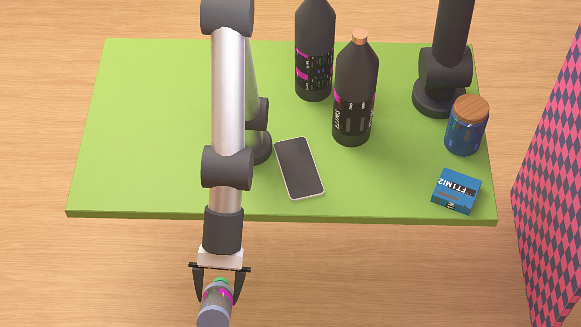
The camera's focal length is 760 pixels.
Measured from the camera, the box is 1.61 metres away.
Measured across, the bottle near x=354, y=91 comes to 0.08 metres.
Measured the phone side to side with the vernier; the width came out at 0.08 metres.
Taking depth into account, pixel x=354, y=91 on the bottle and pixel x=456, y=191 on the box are 0.31 metres apart.
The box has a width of 0.09 metres.
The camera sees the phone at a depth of 1.72 metres.
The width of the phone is 0.08 metres.
